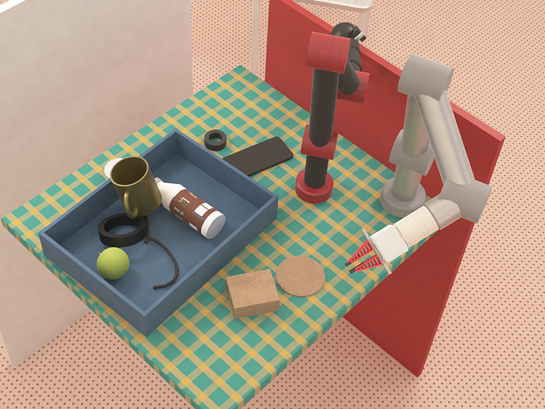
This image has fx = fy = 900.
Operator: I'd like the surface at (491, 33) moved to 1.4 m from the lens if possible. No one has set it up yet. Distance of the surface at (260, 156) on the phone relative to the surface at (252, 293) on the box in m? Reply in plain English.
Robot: It's about 0.4 m.
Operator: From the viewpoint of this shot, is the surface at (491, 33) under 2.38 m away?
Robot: No.
